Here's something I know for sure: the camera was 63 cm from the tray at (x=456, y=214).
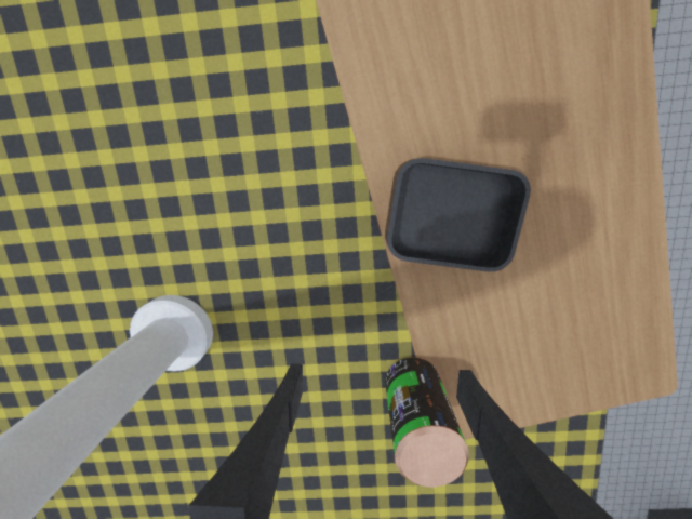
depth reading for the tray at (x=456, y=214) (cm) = 63
